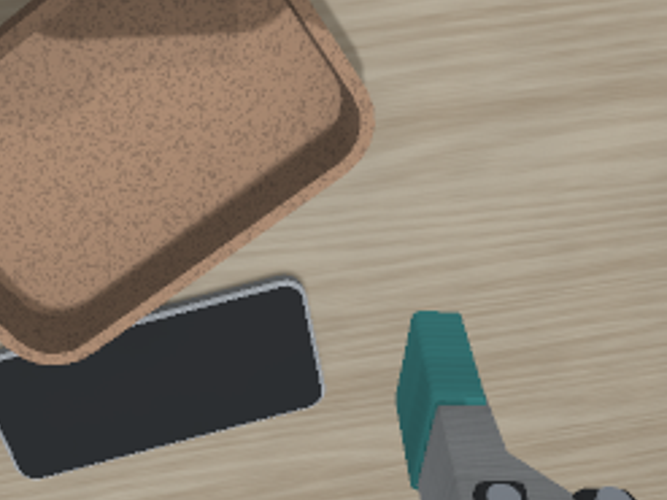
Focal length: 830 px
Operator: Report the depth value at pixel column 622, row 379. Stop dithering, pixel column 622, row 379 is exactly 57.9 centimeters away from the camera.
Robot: 57.9 centimeters
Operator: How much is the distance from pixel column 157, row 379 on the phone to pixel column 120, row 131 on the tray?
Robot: 15.2 centimeters
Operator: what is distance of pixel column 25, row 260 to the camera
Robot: 42.9 centimeters
